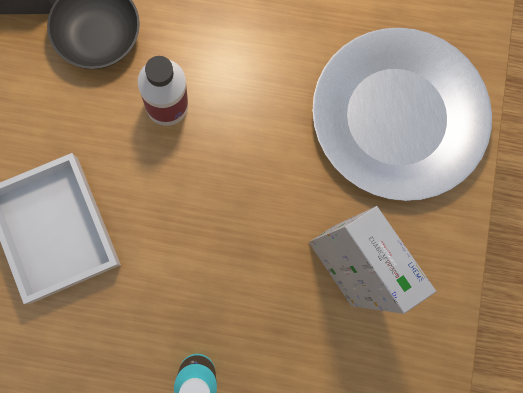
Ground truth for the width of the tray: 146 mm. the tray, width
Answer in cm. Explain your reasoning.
Actual size: about 14.6 cm (from the question)
There's nothing to calculate: the width is 14.6 cm.
